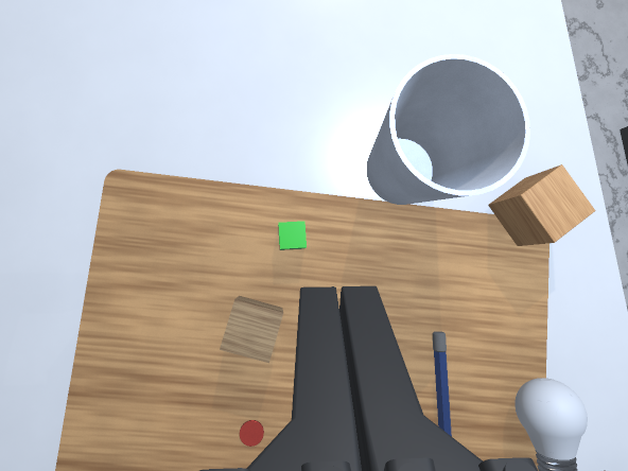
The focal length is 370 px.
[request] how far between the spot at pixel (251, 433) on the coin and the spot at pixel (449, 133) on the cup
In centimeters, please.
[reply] 26.9 centimeters
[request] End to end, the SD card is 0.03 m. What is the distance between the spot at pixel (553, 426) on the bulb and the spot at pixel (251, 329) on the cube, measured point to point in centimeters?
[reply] 22.1 centimeters
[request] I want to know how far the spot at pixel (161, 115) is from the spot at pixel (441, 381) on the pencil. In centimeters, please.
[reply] 30.6 centimeters
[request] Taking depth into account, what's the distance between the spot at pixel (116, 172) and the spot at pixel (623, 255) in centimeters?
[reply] 156.9 centimeters
